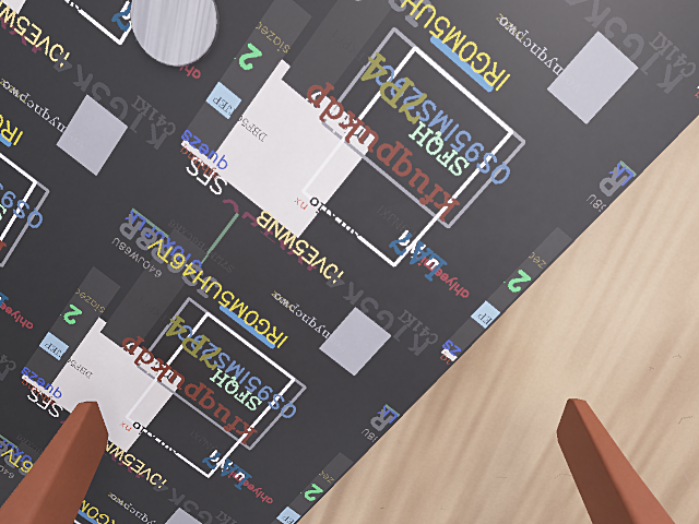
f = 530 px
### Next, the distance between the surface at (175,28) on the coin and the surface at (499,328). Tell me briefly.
I'd say 101 millimetres.

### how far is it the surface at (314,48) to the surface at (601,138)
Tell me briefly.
That's roughly 61 millimetres.

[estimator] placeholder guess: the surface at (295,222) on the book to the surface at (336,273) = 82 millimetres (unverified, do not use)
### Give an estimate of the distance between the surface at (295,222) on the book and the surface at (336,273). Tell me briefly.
My estimate is 15 millimetres.

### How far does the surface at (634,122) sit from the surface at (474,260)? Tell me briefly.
About 42 millimetres.

